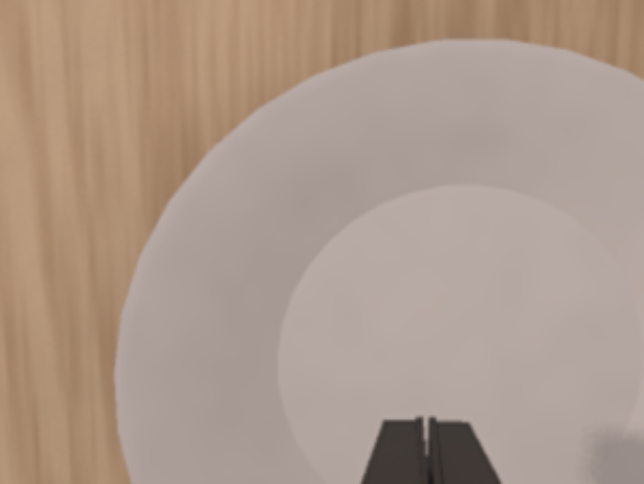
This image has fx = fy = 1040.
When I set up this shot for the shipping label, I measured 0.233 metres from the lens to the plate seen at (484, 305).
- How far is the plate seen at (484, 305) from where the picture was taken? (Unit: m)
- 0.233 metres
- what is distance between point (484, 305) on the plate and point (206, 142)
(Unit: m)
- ~0.072 metres
